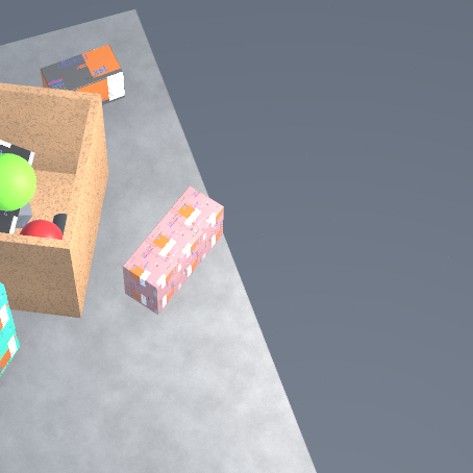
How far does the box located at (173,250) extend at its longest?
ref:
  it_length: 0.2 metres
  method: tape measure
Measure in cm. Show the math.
True size ≈ 20.0 cm (given)
So the length is 20.0 cm.
